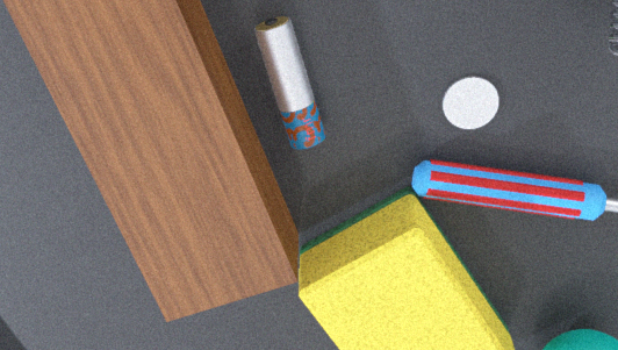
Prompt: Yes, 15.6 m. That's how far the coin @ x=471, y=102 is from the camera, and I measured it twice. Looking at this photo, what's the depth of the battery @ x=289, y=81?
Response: Looks like 14.9 inches.

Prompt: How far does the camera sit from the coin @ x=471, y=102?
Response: Roughly 15.6 inches. The 15.6 m figure must have the wrong number or unit.

